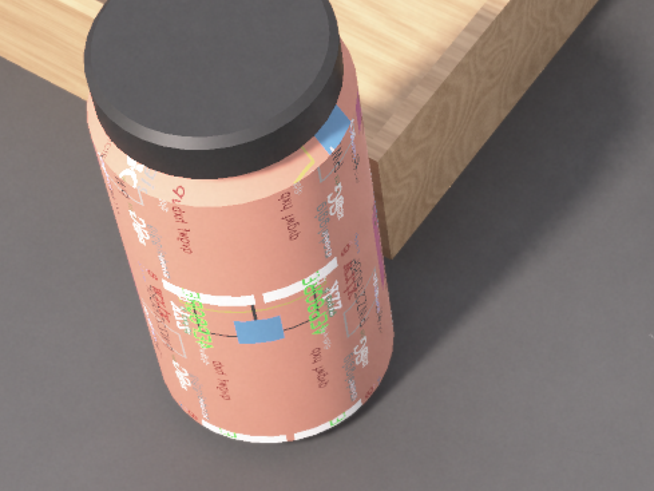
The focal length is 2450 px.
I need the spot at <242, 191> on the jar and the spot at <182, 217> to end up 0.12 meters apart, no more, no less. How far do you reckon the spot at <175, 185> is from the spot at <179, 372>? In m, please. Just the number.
0.087
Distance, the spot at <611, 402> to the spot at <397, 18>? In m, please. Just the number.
0.143
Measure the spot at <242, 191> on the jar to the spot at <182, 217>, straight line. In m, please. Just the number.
0.016
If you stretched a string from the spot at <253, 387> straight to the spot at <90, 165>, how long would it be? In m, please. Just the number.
0.116
